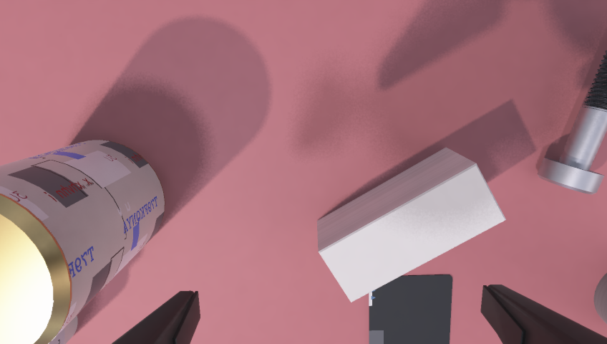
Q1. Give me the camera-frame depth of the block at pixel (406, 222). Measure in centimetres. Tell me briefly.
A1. 20.6 centimetres.

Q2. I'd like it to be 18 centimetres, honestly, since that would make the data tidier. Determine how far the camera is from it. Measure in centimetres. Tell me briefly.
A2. Approximately 20.6 centimetres.

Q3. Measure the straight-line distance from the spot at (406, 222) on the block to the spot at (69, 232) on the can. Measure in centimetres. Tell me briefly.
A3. Approximately 15.1 centimetres.

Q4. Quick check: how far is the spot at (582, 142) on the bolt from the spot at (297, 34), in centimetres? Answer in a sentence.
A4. I'd say 16.7 centimetres.

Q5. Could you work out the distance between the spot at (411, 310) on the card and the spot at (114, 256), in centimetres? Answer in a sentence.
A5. They're about 18.6 centimetres apart.

